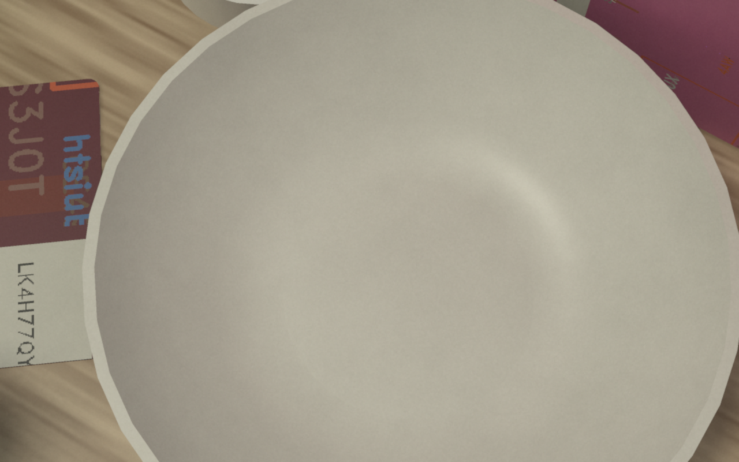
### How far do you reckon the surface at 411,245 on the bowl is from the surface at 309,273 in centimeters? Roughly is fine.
3 centimeters

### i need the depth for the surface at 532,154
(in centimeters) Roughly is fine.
33 centimeters

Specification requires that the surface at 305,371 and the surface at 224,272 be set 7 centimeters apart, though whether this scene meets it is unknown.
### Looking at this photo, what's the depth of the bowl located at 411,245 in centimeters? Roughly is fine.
33 centimeters

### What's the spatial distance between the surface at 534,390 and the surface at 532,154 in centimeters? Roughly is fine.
7 centimeters

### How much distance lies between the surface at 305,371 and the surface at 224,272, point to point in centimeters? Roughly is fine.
4 centimeters

